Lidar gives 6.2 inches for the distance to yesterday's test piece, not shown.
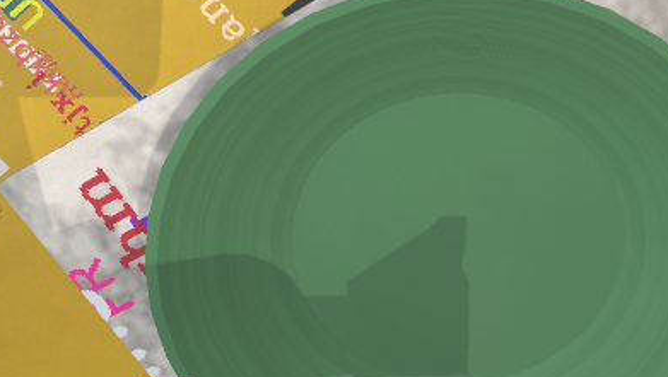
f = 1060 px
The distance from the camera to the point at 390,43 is 10 inches.
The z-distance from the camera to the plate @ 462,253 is 11.4 inches.
